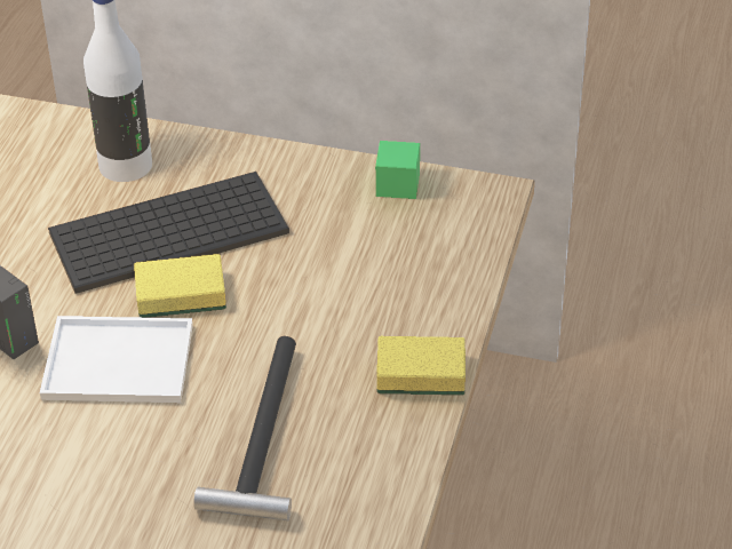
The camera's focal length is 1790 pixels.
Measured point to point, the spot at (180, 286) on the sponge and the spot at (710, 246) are 1.48 meters apart.
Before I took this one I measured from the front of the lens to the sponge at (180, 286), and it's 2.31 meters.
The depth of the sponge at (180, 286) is 2.31 meters.
